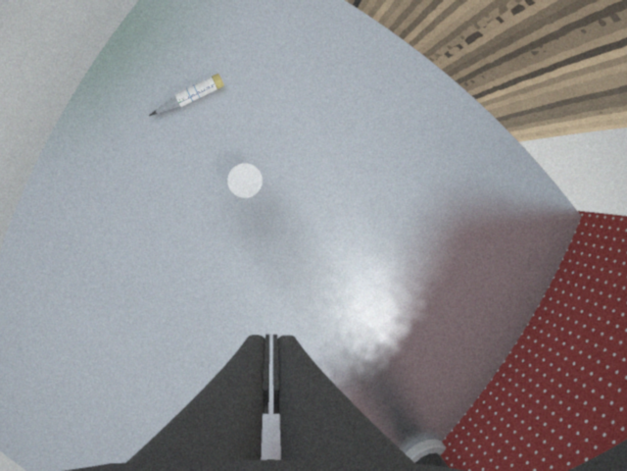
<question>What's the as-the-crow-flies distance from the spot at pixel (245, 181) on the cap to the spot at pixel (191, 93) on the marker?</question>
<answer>~5 inches</answer>
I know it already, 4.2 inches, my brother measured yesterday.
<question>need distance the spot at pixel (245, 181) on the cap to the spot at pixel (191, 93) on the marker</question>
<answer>4.2 inches</answer>
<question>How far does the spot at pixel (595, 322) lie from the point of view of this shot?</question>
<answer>~13 inches</answer>
